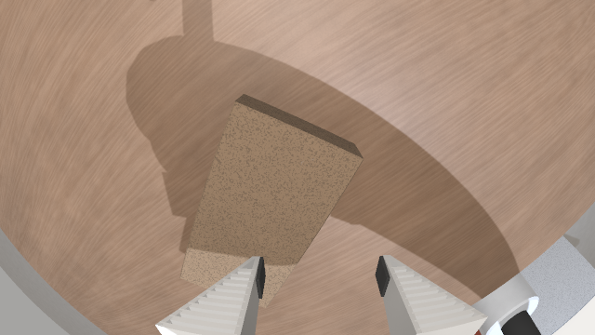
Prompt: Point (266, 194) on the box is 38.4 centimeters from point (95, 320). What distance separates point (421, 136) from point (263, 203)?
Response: 10.6 centimeters

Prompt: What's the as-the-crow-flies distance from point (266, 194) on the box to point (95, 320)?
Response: 38.4 centimeters

